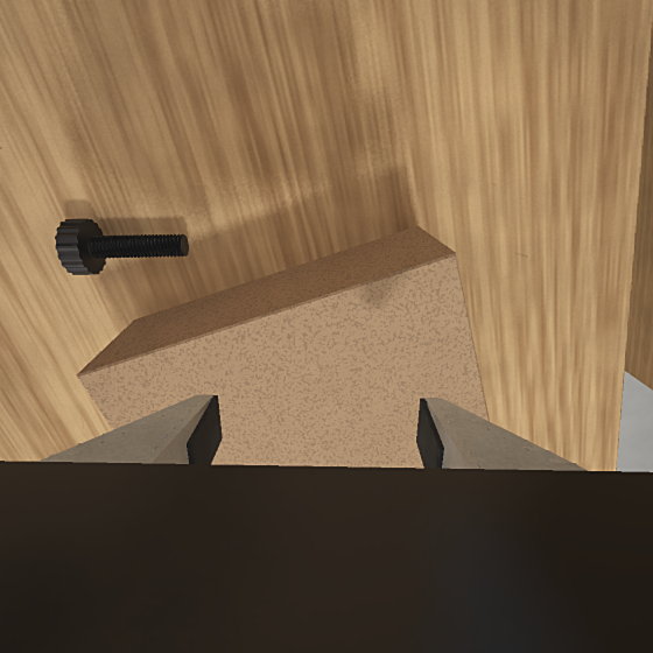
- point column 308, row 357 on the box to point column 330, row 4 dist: 0.135m.
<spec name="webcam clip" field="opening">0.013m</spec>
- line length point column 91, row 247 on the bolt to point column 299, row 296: 0.095m.
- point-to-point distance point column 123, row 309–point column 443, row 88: 0.178m.
